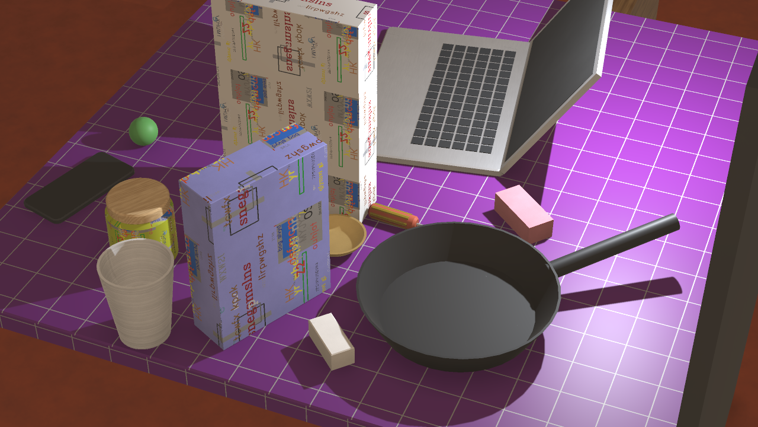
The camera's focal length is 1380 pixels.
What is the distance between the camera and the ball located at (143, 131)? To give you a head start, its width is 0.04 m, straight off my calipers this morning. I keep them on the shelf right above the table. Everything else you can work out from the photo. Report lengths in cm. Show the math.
Real span = 4.0 cm, as given
Edges: (133, 141), (153, 121)
Apparent span = sqrt((153 - 133)**2 + (141 - 121)**2) = 28 px
Depth = focal length * real span / apparent span = 1380 * 4.0 / 28 = 197.1 cm
